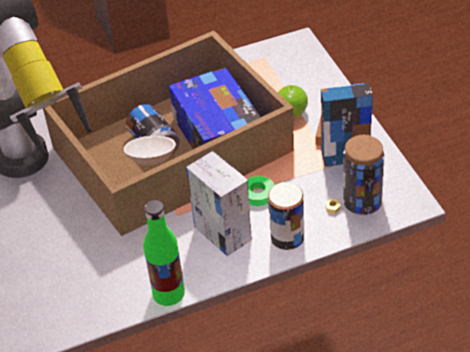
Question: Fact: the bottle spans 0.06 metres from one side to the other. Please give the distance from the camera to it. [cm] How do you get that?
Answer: Physical span ≈ 6.0 cm (as stated)
Edges: (144, 256), (178, 250)
Apparent span = sqrt((178 - 144)^2 + (256 - 250)^2) = 35 px
Focal length ≈ 1090 px
Distance from the camera = focal length * physical span / apparent span = 1090 * 6.0 / 35 = 186.9 cm
